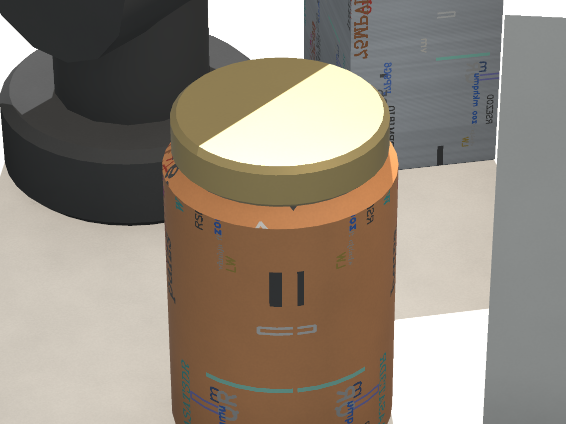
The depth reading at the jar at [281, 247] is 74 centimetres.
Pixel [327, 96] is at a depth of 76.4 centimetres.
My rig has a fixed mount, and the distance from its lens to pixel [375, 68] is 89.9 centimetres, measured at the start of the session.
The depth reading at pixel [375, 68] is 89.9 centimetres.
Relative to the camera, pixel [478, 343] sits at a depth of 83.5 centimetres.
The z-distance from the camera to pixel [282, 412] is 75.4 centimetres.
